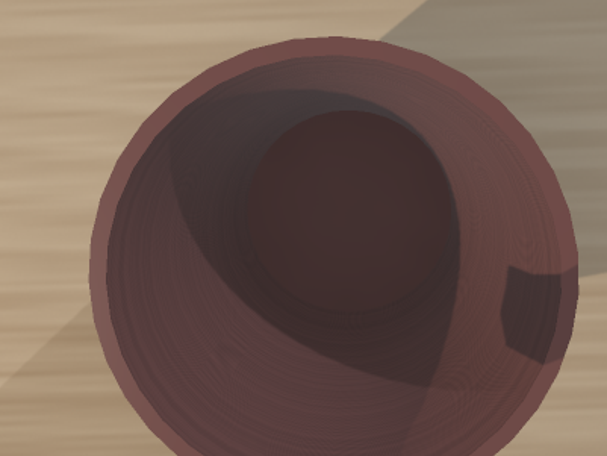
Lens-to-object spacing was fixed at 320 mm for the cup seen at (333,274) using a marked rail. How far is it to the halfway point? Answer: That comes to 160 mm.
